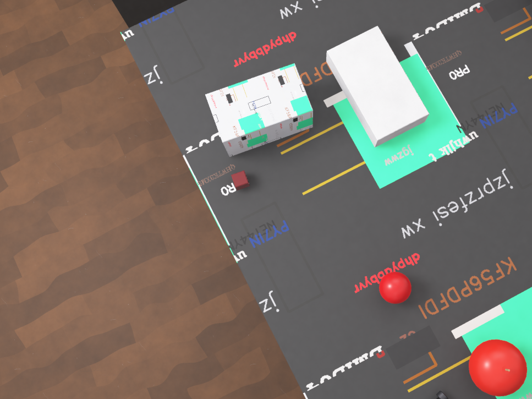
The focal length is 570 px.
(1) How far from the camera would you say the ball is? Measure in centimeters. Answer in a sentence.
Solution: I'd say 74.5 cm.
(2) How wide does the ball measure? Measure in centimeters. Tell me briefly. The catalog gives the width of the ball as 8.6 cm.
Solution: 8.6 cm wide.
